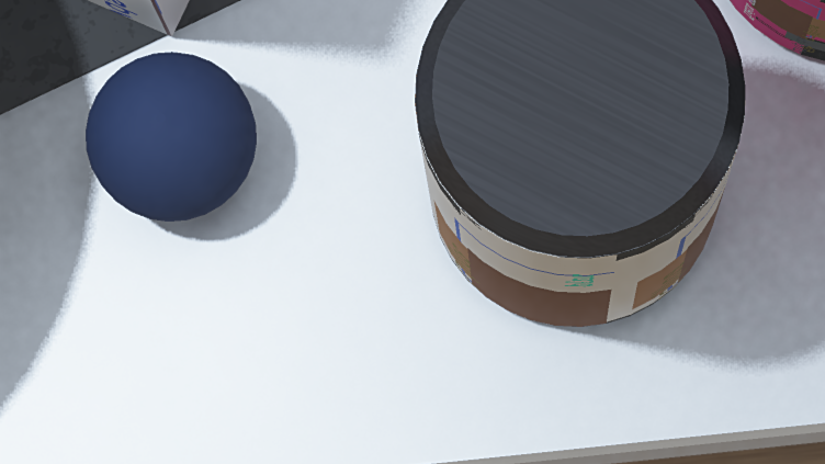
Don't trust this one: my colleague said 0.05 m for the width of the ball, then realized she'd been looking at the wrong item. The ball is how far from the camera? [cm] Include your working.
Real size ≈ 4.2 cm
Edge pixels: (86, 136), (256, 136)
Apparent size = 256 − 86 = 170 px
Focal length ≈ 2980 px
Distance from the camera = focal length × real size / apparent size = 2980 × 4.2 / 170 = 73.6 cm
